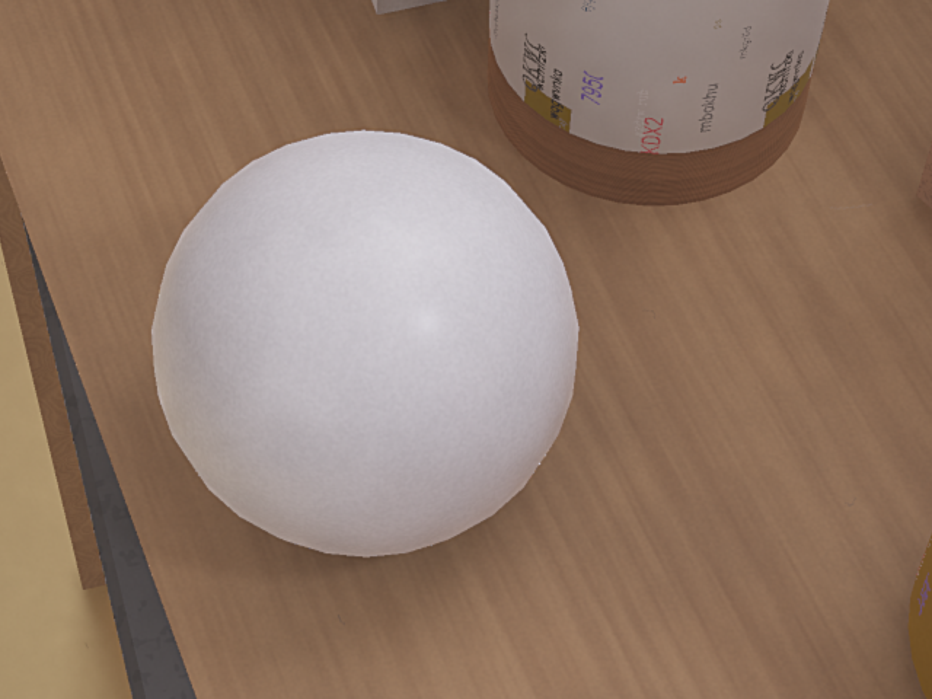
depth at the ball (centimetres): 32.1
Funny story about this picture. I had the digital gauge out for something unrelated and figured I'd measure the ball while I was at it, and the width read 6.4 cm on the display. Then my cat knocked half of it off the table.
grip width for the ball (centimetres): 6.4
